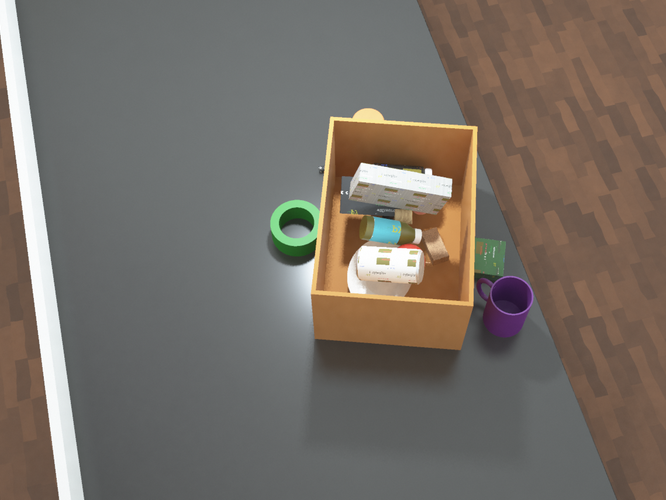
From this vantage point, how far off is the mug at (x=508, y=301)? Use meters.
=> 1.95 m
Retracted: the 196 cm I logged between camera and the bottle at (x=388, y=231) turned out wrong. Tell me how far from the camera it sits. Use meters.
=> 1.82 m
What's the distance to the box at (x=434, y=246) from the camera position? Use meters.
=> 1.99 m
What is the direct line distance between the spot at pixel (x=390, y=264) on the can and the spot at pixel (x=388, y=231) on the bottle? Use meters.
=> 0.1 m
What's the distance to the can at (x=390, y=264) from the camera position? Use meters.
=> 1.75 m
